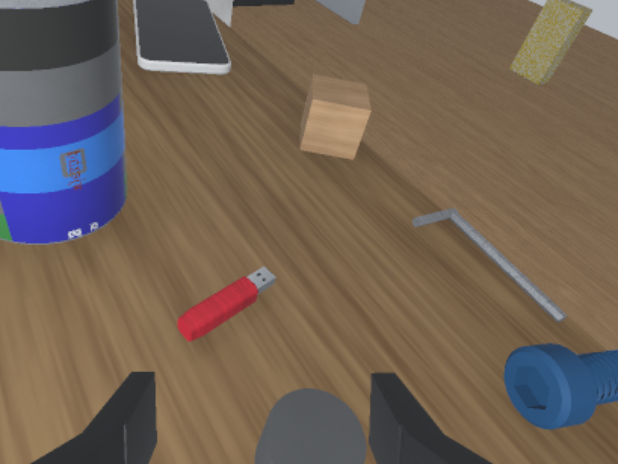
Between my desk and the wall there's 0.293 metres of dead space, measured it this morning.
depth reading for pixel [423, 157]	1.932 metres
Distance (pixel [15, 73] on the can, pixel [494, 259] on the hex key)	0.24 metres
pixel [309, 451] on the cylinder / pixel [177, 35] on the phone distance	0.346 metres
